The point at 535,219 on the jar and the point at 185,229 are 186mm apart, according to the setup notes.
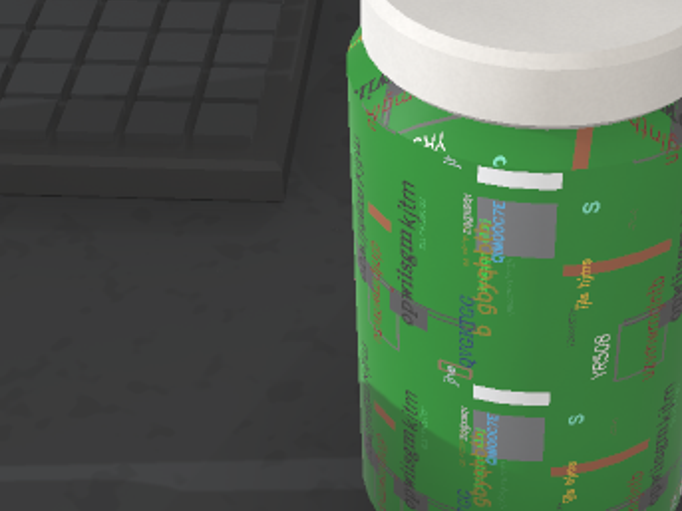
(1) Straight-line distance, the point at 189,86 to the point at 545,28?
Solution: 219mm
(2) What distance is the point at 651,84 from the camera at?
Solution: 281mm
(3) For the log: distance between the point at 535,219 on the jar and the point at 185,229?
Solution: 186mm
